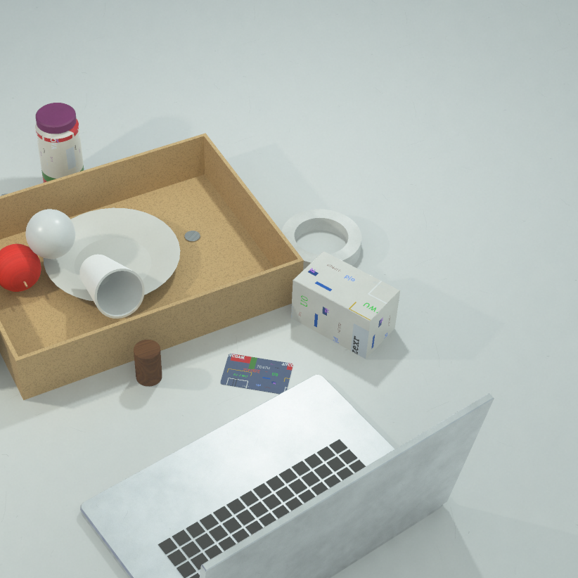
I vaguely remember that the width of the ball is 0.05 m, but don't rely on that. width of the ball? 0.06 m.
